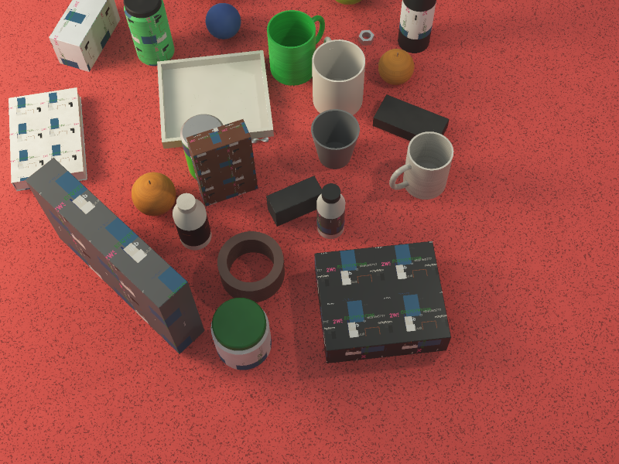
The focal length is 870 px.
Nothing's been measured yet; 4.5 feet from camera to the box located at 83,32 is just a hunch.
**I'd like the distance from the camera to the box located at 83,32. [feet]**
5.2

